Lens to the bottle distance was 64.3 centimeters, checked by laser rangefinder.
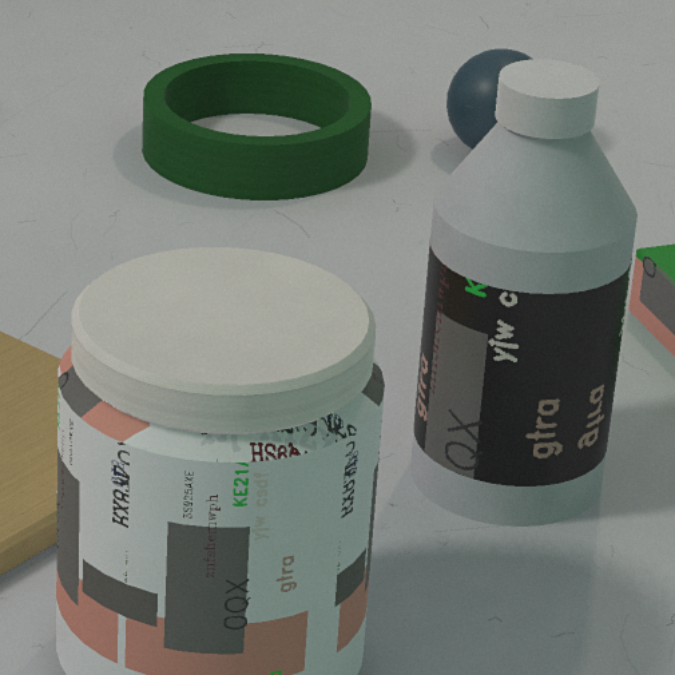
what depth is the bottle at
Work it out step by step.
Depth ≈ 64.3 cm (from the question)
Answer: 64.3 cm
